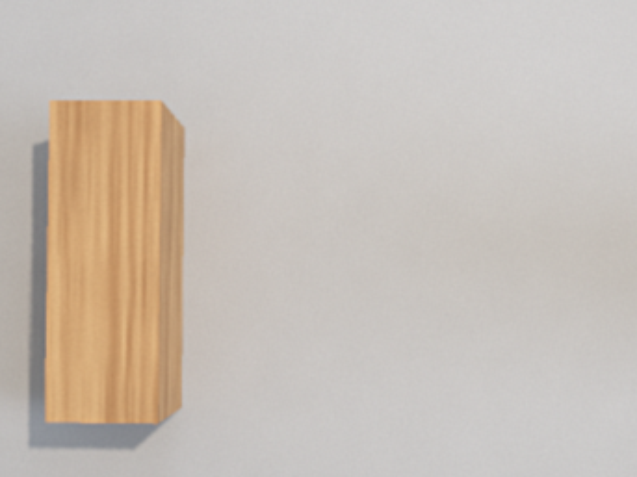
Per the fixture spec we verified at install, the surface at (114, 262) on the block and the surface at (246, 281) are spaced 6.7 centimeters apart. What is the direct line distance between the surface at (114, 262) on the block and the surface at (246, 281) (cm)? It's 6.7 centimeters.
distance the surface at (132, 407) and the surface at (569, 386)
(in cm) I get 15.5 centimeters.
